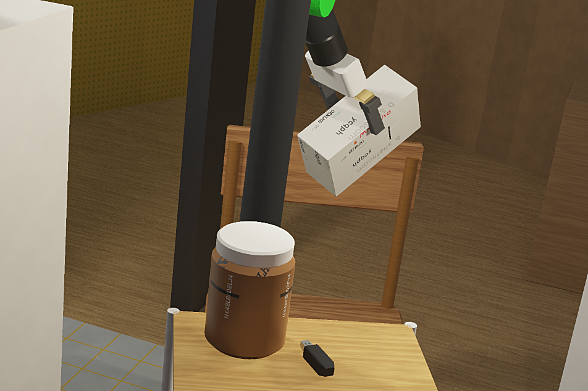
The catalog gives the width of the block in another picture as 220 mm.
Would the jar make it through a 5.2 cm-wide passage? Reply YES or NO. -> NO
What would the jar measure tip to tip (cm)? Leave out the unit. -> 11.8
